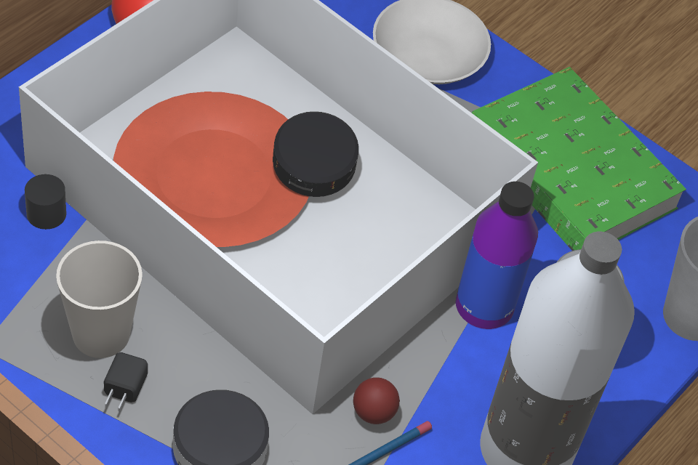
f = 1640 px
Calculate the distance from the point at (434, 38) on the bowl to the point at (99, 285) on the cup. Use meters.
About 0.51 meters, straight-line.
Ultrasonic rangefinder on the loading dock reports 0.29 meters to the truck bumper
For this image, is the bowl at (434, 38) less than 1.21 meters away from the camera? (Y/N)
N
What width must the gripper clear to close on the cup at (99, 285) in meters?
0.07 meters or so.
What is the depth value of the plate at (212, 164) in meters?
Its depth is about 1.67 meters.
